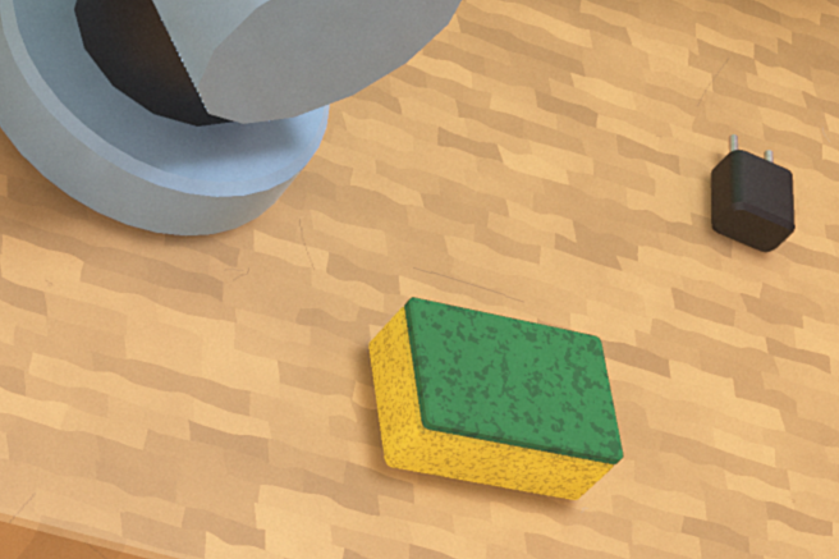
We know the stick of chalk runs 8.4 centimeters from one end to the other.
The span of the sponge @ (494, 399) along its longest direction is 9.7 centimeters.
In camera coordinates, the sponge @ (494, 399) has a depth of 112.1 centimeters.
